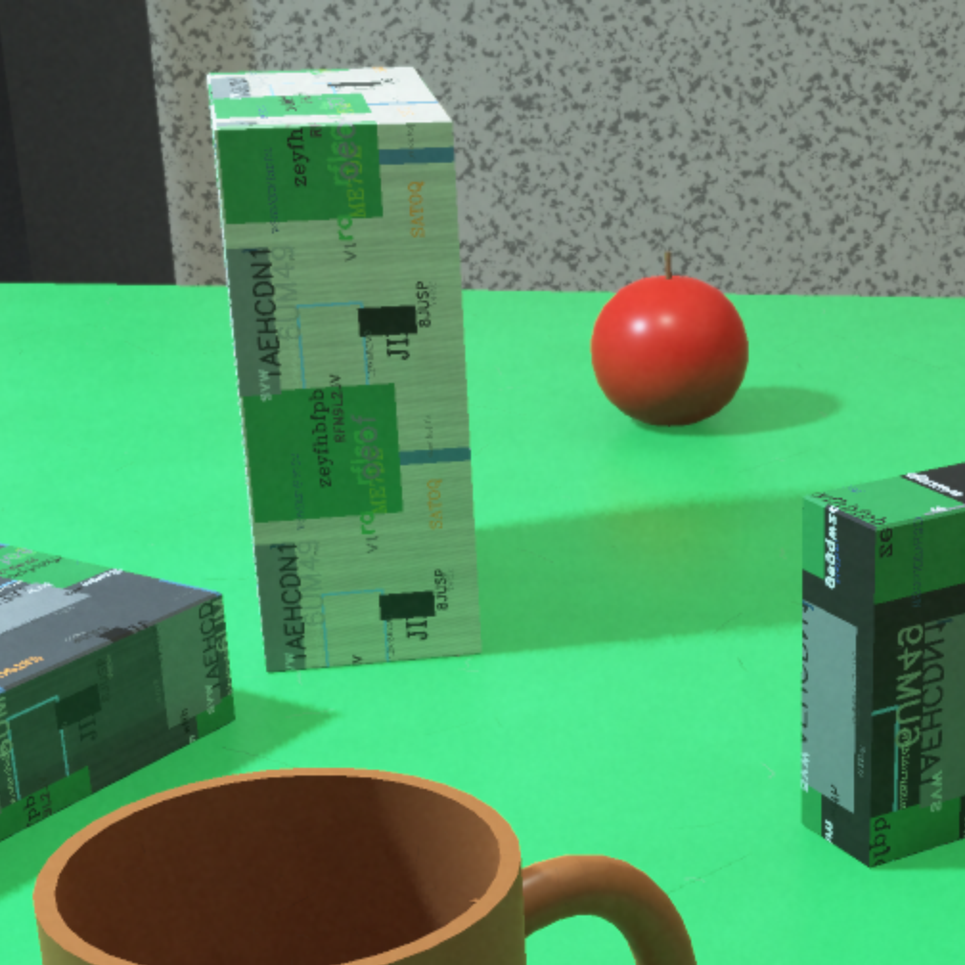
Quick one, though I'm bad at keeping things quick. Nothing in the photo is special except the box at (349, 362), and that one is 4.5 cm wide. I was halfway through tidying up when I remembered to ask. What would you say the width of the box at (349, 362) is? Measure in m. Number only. 0.045
